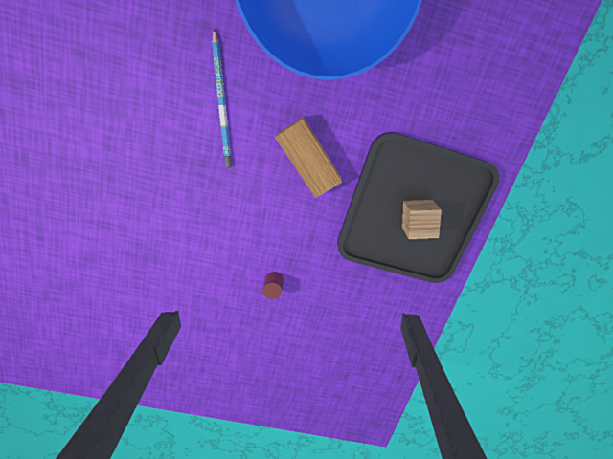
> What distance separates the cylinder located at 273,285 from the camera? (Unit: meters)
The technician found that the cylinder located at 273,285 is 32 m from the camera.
32 m can't be right. It looks like about 0.482 m.
